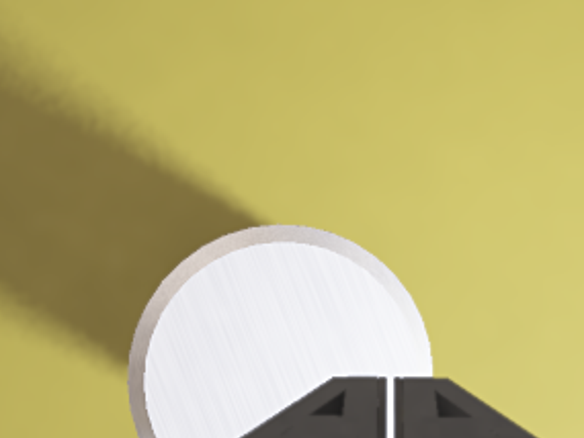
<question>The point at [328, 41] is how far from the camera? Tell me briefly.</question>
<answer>The distance from the camera to the point at [328, 41] is 32 cm.</answer>
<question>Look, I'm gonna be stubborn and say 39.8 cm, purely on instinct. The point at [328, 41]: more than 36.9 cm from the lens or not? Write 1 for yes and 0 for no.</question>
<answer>0</answer>
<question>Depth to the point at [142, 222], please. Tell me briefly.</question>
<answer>Relative to the camera, the point at [142, 222] sits at a depth of 31.3 cm.</answer>
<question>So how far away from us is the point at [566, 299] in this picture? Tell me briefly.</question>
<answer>Along the camera's viewing axis, the point at [566, 299] is 31.6 cm out.</answer>
